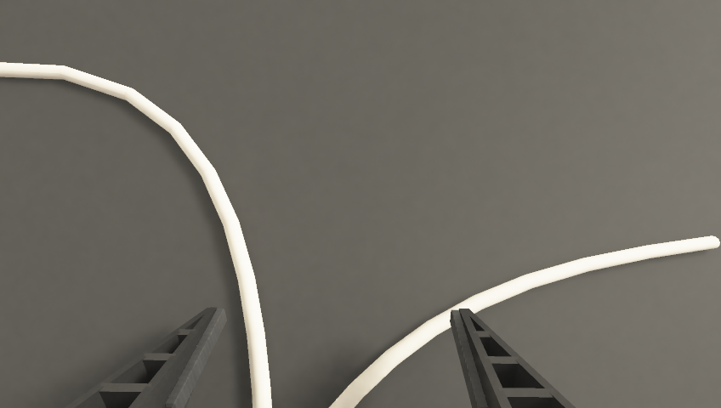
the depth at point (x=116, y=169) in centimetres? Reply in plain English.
Maybe 12.7 centimeters.
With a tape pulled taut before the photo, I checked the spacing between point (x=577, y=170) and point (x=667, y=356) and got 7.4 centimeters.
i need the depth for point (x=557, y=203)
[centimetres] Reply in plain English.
It's 14.9 centimeters away.
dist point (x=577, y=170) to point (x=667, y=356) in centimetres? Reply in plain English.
Straight line: 7.4 centimeters.
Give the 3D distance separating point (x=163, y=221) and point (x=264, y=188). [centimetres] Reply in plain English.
I get 3.4 centimeters.
